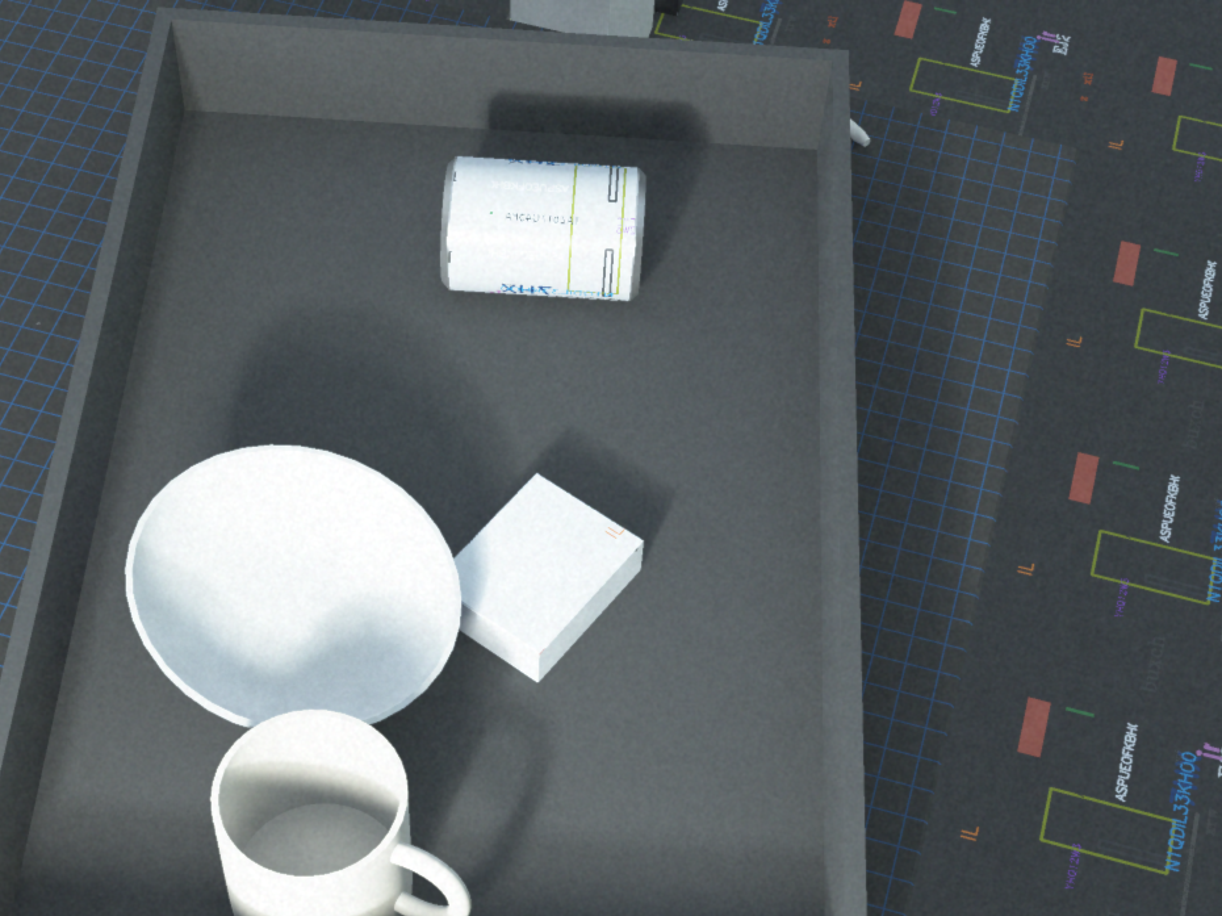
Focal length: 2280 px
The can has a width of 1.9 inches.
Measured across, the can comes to 1.9 inches.
